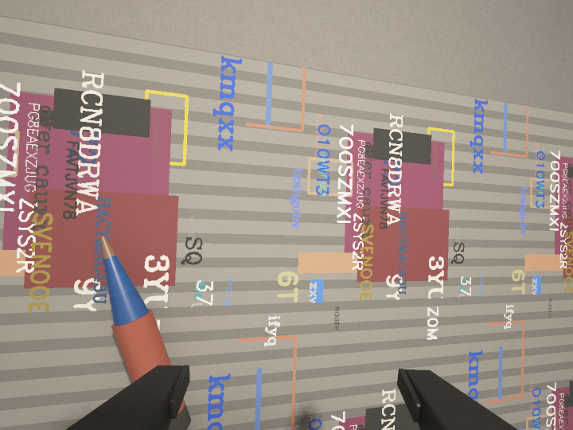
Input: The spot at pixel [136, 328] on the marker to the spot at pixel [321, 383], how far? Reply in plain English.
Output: Estimated: 10.3 centimeters.
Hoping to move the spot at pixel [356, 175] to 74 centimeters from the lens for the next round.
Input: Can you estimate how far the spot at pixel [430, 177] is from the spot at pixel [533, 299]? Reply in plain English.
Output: Somewhere around 11.5 centimeters.
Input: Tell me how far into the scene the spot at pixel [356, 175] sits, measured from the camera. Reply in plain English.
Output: Roughly 20 centimeters from the viewpoint.
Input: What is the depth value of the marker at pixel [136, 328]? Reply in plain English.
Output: 14.9 centimeters.
